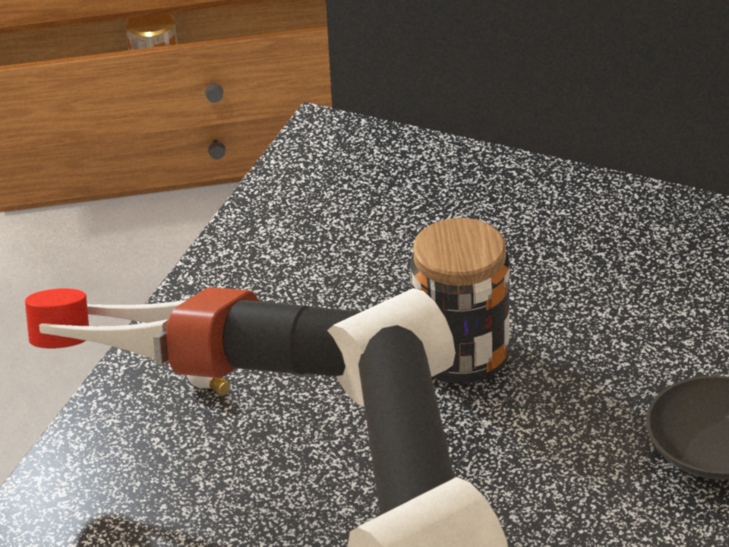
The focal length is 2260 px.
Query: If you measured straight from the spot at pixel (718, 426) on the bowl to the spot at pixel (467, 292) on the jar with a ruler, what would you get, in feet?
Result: 0.8 feet.
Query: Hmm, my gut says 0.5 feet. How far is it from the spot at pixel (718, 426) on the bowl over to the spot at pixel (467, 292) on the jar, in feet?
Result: 0.8 feet.
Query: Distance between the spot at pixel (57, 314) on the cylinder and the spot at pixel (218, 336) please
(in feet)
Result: 0.5 feet.
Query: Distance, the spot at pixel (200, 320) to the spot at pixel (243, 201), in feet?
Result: 1.5 feet.
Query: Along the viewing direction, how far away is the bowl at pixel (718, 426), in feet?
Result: 6.3 feet.
